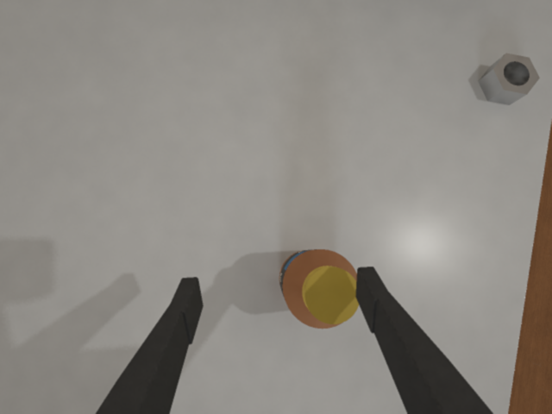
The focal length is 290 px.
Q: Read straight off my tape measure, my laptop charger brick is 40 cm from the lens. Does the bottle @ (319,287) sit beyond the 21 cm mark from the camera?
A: no
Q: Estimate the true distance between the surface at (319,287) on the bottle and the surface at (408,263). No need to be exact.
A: Somewhere around 14 cm.
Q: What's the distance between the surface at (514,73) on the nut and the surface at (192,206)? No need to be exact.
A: About 34 cm.
